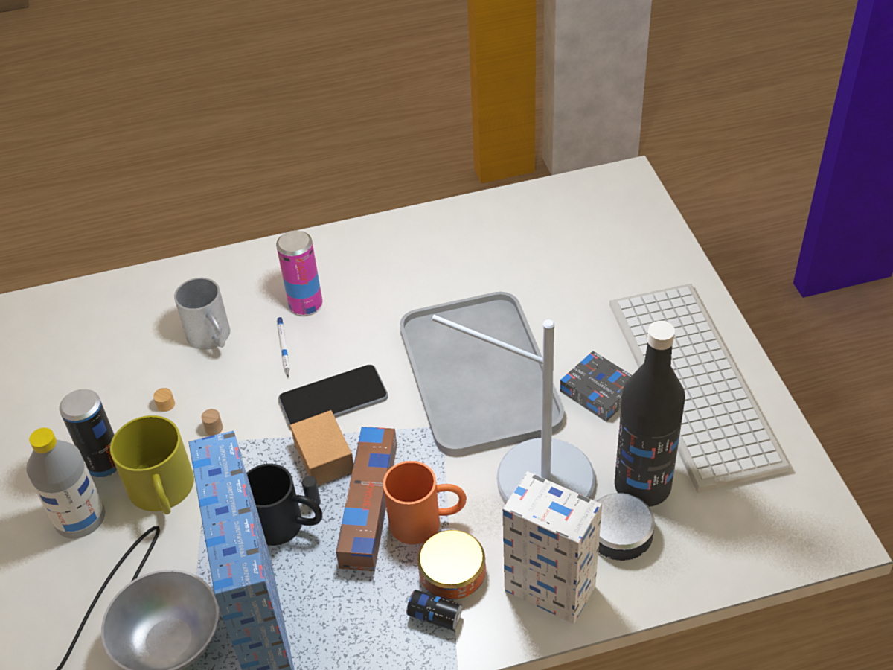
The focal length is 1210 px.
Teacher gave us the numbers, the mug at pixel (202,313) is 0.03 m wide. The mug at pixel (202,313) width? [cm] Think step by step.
Actual size = 3.0 cm (given)
There's nothing to calculate: the width is 3.0 cm.
